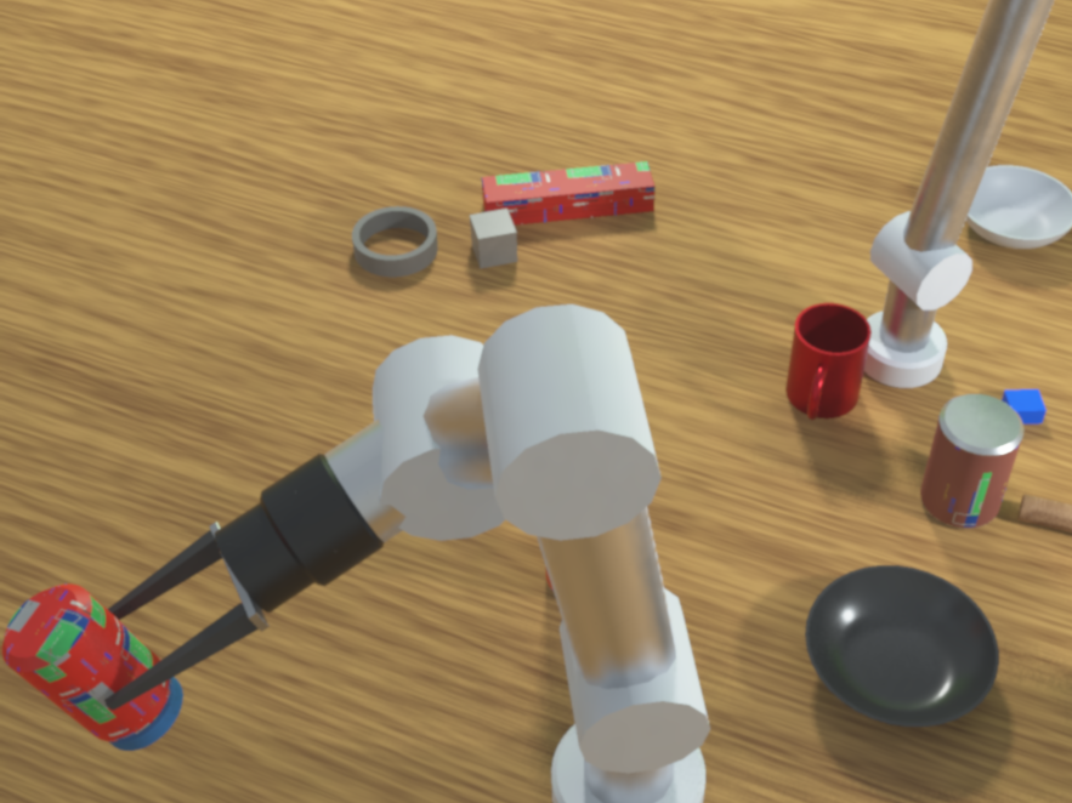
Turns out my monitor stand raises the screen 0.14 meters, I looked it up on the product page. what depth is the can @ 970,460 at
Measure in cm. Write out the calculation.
Physical size ≈ 12.5 cm
Opposite edges: (953, 525), (989, 395)
Size in pixels = √((989 − 953)² + (525 − 395)²) = 135 px
Focal length ≈ 1430 px
Depth = focal length × physical size ÷ size in pixels = 1430 × 12.5 ÷ 135 = 132.4 cm
